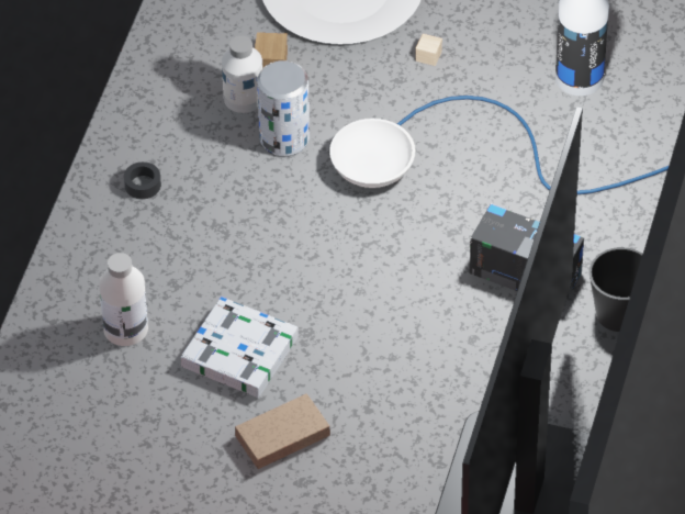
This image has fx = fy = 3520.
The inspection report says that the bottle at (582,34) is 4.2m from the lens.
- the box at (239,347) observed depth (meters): 4
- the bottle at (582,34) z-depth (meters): 4.2
